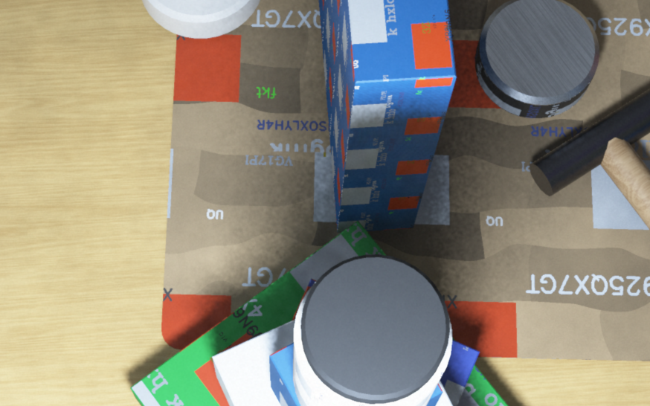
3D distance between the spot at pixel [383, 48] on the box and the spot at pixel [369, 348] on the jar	0.18 m
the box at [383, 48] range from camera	0.79 m
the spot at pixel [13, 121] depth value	1.07 m
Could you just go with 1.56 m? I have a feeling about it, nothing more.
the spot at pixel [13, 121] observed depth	1.07 m
